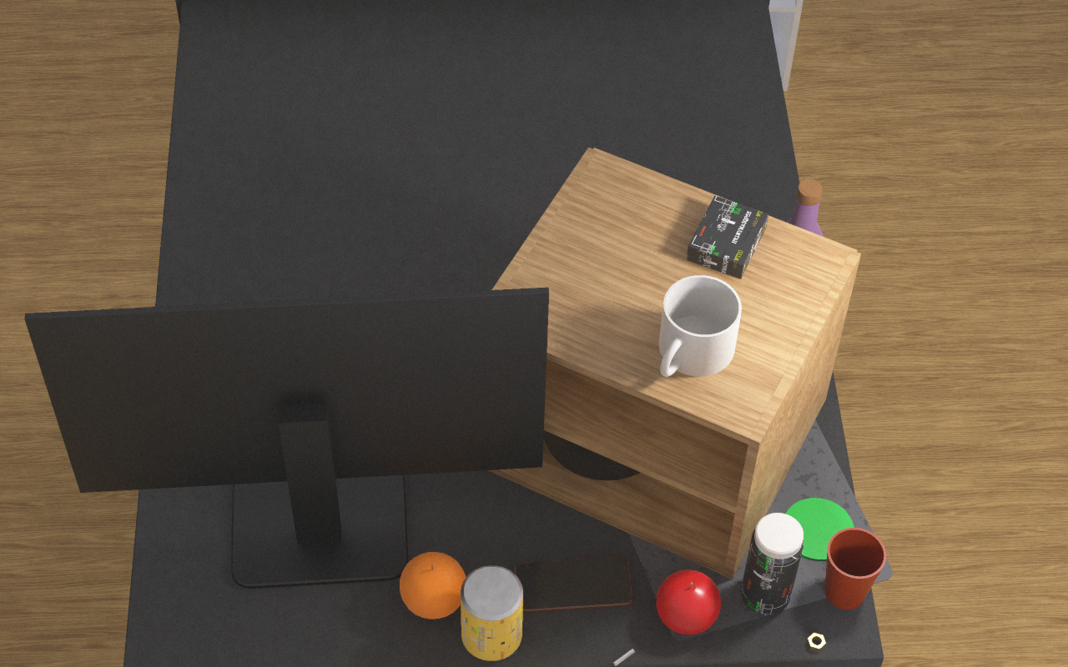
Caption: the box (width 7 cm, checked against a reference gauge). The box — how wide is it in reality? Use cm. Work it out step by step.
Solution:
Physical size = 7.0 cm, as given
Answer: 7.0 cm
